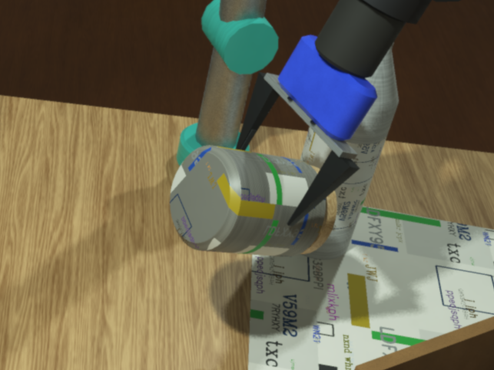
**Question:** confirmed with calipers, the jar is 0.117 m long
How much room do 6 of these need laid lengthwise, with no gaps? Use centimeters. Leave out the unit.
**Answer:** 70.2

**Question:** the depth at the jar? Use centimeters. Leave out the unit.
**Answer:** 65.1

